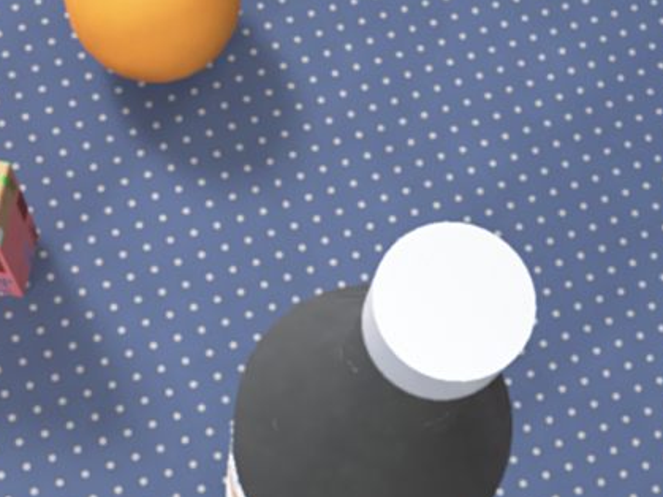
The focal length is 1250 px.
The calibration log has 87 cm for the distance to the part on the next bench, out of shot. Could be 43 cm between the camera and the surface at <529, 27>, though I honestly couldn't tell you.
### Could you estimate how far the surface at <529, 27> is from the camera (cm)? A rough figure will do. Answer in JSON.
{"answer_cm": 59}

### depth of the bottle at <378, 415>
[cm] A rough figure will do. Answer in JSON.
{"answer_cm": 27}

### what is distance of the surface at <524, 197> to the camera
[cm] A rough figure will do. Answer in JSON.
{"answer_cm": 56}

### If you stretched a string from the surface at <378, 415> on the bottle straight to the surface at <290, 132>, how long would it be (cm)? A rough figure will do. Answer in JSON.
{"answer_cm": 31}

